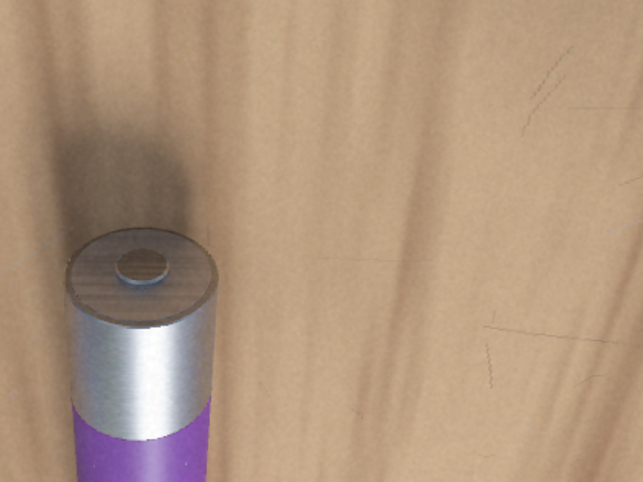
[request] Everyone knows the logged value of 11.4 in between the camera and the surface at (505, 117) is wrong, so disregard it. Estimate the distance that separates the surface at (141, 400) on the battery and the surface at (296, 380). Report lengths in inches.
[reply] 1.3 in.
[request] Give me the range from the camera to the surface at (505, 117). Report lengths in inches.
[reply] 4.6 in.
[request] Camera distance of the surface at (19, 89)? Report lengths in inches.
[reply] 4.2 in.
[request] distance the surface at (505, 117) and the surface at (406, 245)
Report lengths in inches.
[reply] 0.9 in.
